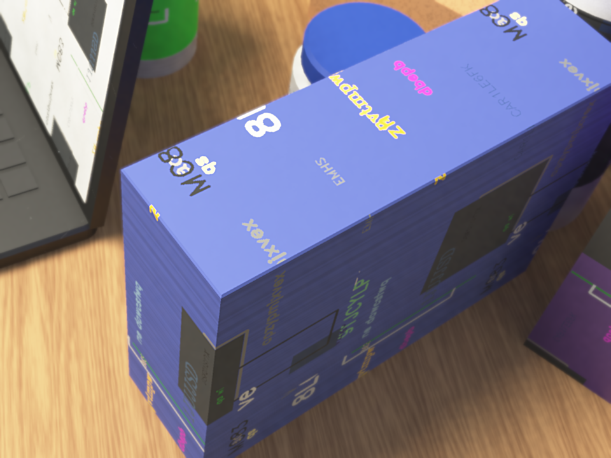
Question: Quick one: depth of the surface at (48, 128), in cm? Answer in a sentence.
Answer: I'd estimate 50.8 cm.

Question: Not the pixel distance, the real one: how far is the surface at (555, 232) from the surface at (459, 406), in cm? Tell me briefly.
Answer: approx 13.3 cm

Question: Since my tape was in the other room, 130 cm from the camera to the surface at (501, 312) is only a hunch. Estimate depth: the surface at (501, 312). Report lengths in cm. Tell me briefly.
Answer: 50.2 cm.

